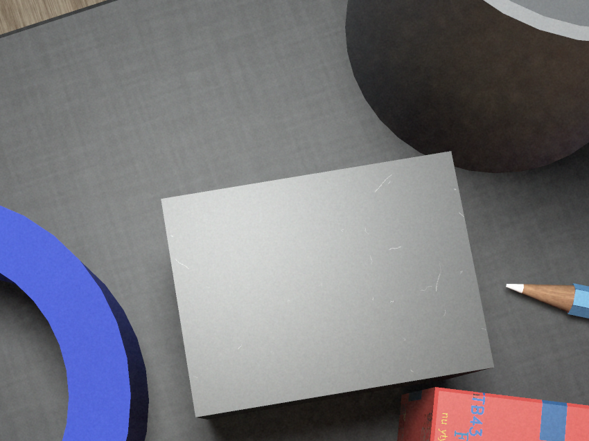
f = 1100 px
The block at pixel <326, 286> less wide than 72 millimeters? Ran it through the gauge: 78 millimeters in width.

Nope.

